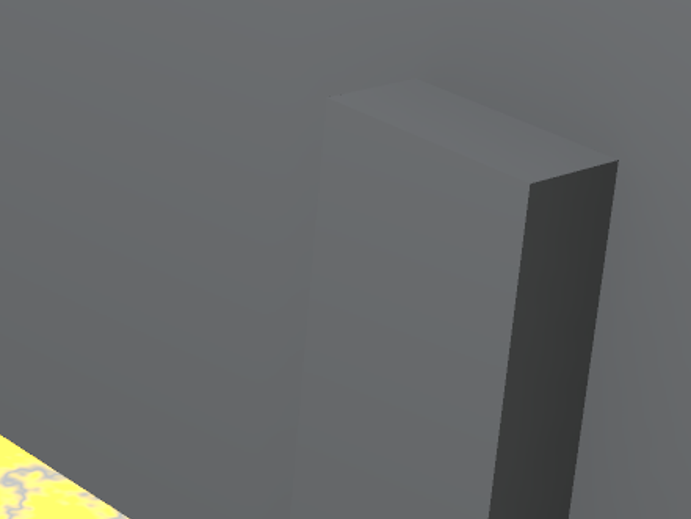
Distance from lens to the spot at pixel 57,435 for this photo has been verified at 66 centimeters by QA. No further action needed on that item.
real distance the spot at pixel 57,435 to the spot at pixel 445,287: 20.3 centimeters
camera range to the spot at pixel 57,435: 66 centimeters
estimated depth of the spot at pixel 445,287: 49 centimeters
